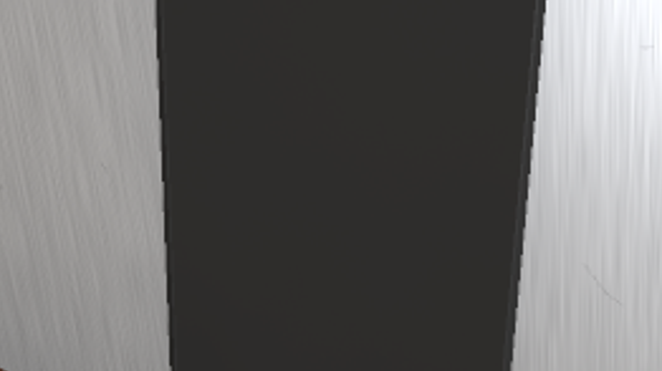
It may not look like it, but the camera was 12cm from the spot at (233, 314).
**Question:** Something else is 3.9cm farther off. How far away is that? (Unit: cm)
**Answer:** That comes to 15.9cm.

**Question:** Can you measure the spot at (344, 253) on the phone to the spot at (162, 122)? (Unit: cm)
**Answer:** I get 3.2cm.

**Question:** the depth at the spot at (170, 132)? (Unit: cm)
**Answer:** The depth is 11.2cm.

